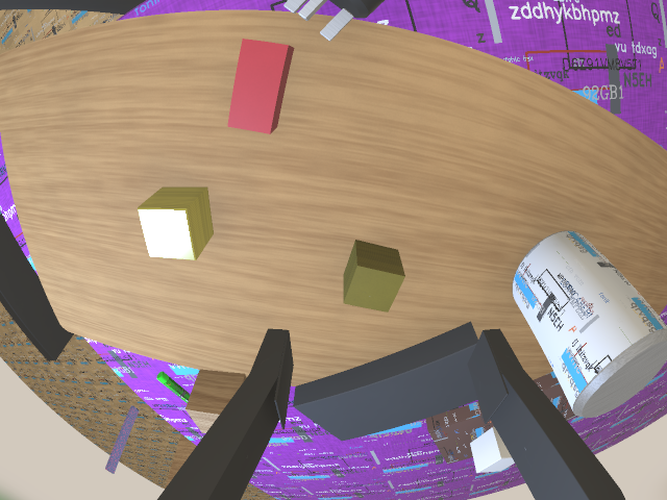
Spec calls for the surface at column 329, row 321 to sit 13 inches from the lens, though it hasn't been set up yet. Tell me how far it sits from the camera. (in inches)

9.2 inches

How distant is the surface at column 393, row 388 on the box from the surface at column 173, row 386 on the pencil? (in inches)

8.7 inches

